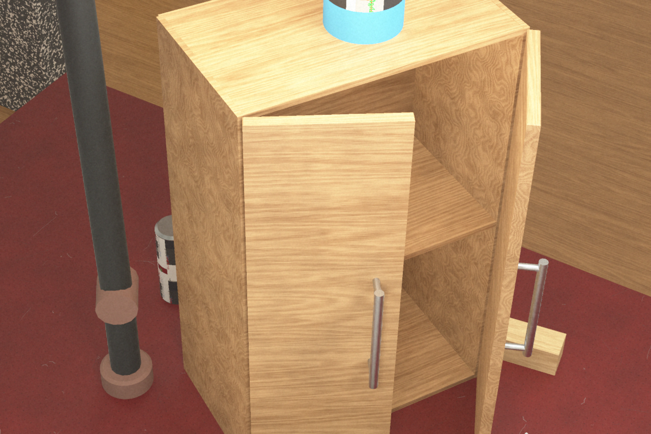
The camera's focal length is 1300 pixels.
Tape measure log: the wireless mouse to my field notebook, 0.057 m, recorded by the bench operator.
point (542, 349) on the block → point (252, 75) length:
0.7 m
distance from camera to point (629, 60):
3.8 m
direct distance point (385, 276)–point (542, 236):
1.8 m
